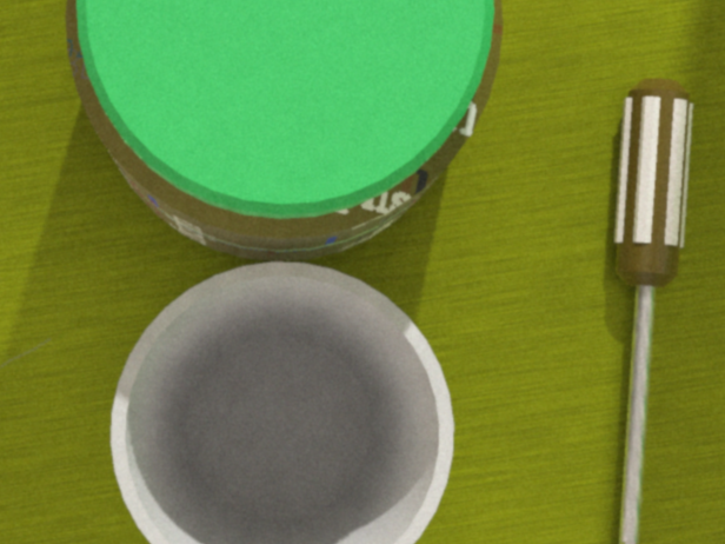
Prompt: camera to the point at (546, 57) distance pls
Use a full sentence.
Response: The depth of the point at (546, 57) is 603mm.

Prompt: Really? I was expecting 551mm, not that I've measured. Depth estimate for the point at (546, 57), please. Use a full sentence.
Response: Measured from the camera, the point at (546, 57) is 603mm away.

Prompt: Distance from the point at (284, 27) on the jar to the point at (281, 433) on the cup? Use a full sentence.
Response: A straight line from the point at (281, 433) on the cup to the point at (284, 27) on the jar would be 140mm long.

